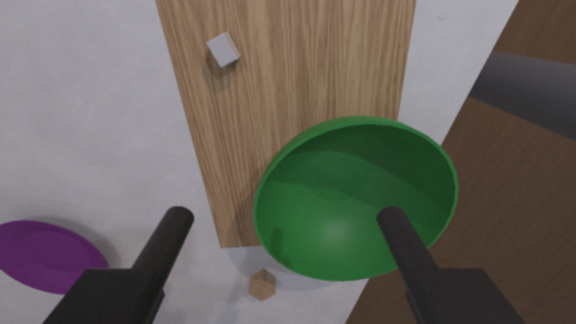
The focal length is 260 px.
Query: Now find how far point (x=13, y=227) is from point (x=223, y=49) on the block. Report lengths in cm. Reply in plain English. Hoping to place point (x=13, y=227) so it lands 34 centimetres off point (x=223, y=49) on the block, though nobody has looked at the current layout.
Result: Between point (x=223, y=49) on the block and point (x=13, y=227), the distance is 36.4 centimetres.
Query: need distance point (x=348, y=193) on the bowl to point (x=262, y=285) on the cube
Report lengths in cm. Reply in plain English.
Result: In the real scene, point (x=348, y=193) on the bowl and point (x=262, y=285) on the cube are separated by 19.1 centimetres, point to point.
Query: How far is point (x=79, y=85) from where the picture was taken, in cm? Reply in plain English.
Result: The range from the camera to point (x=79, y=85) is 26.4 centimetres.
